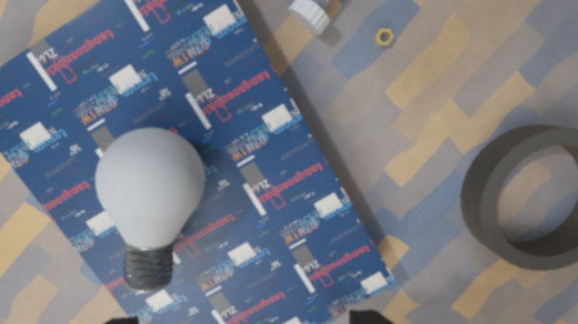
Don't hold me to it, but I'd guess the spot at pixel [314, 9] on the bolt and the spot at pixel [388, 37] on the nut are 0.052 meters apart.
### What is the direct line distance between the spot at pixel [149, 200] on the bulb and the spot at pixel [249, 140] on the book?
They're about 0.071 meters apart.

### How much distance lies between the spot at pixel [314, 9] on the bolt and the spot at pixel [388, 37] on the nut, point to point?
It comes to 0.056 meters.

